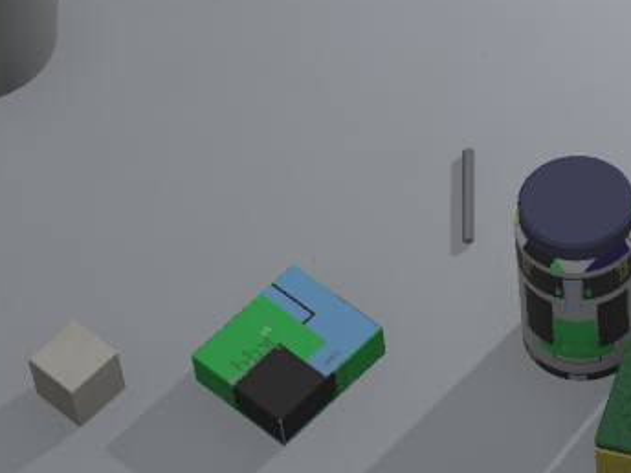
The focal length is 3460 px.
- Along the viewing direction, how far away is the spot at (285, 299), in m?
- 1.96 m
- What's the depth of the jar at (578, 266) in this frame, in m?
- 1.85 m
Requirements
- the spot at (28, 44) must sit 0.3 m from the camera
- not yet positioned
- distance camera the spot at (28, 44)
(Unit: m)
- 2.07 m
